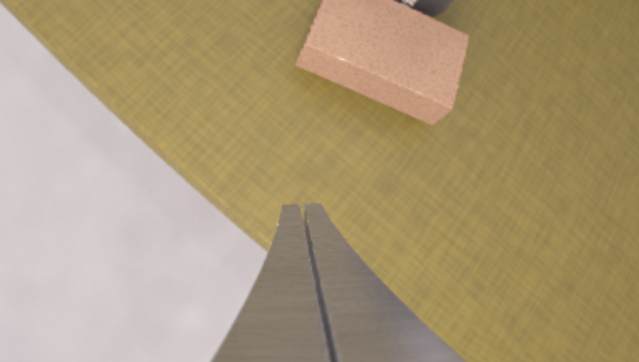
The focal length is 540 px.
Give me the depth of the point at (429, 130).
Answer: About 350 millimeters.
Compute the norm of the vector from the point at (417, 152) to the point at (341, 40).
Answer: About 88 millimeters apart.
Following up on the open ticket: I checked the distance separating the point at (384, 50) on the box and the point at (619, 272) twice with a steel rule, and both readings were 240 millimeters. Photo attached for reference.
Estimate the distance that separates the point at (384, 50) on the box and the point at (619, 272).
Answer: I'll go with the given 240 millimeters.
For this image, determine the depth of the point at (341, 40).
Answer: 309 millimeters from the camera.
